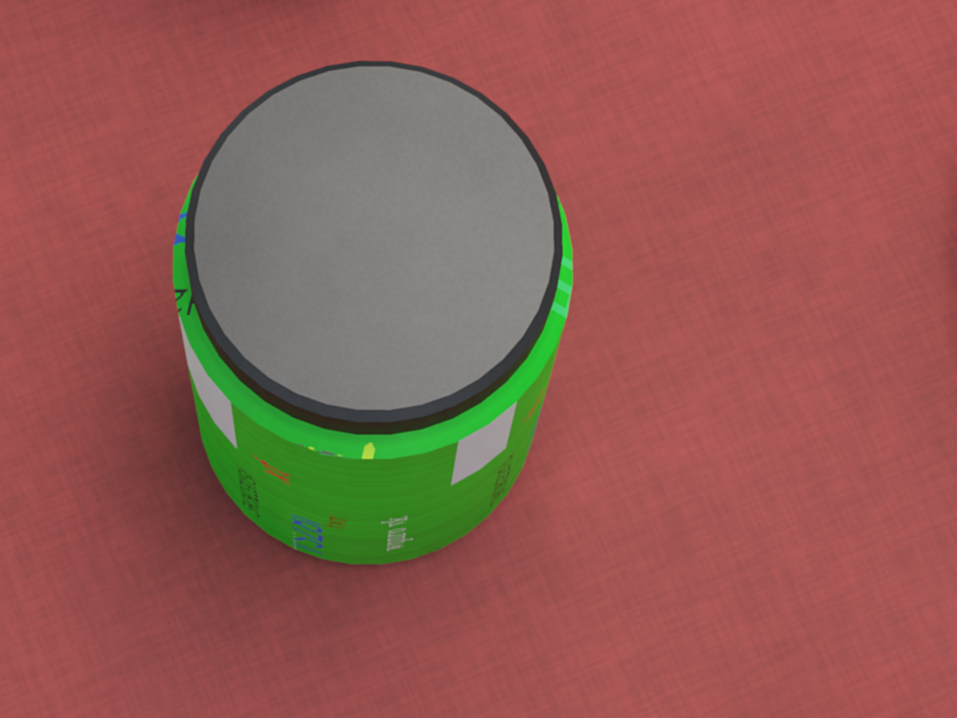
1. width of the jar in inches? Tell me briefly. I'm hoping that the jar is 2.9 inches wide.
I'd put it at 3.2 inches.
